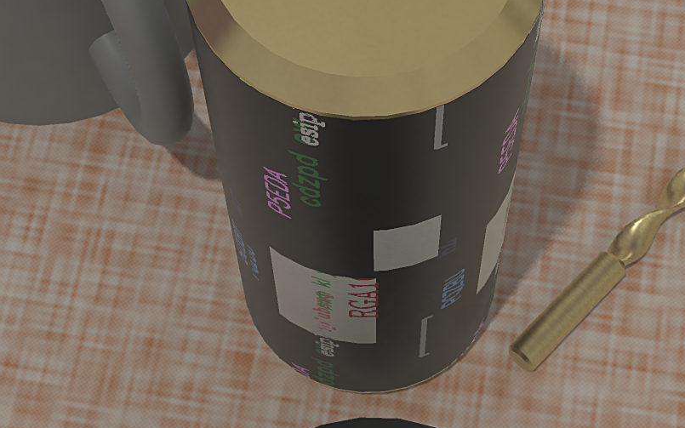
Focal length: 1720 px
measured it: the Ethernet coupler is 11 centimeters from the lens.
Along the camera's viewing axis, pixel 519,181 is 37 centimeters out.
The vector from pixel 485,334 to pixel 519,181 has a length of 4 centimeters.
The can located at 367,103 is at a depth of 23 centimeters.
